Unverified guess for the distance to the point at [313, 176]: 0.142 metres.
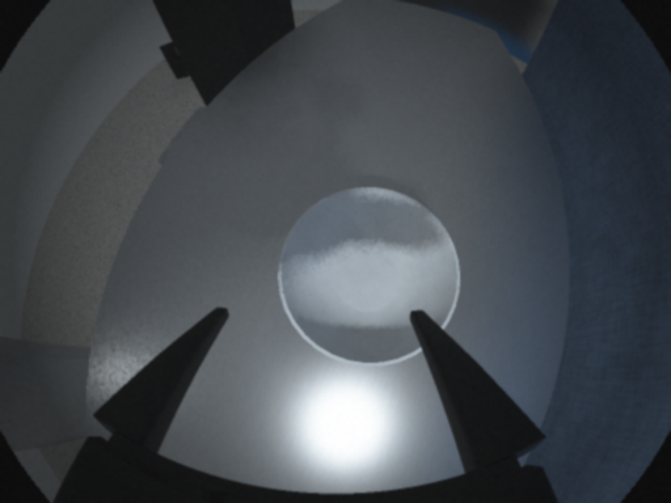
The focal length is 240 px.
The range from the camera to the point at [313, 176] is 0.277 metres.
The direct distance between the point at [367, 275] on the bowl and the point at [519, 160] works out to 0.323 metres.
